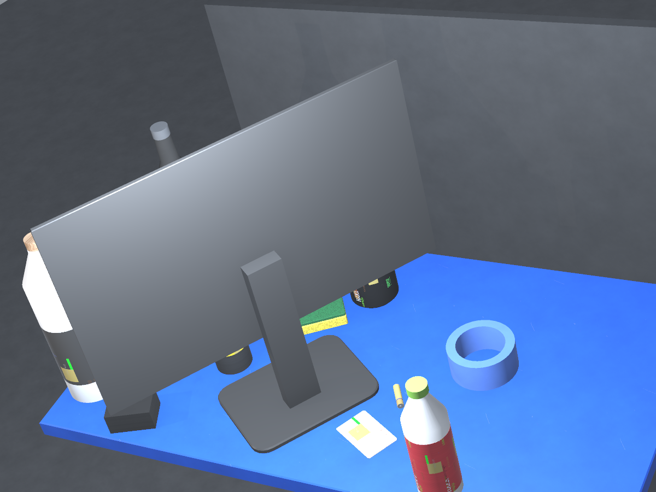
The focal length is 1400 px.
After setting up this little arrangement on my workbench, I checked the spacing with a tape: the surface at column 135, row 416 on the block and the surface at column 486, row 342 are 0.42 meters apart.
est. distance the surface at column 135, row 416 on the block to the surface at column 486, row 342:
0.42 meters
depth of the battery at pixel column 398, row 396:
1.6 meters
